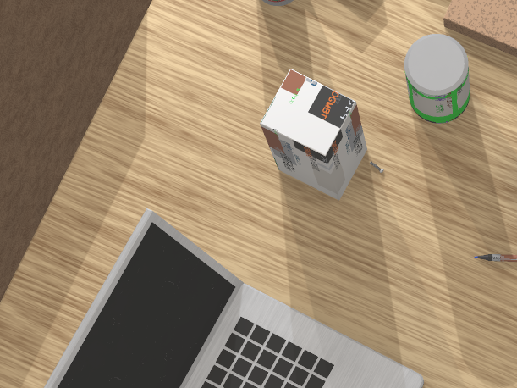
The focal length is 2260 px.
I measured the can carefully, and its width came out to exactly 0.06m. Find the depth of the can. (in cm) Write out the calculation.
Physical size = 6.0 cm (given)
Edges: (406, 80), (468, 77)
Size in pixels = √((468 - 406)² + (80 - 77)²) = 62 px
Distance = focal length × physical size / size in pixels = 2260 × 6.0 / 62 = 218.7 cm
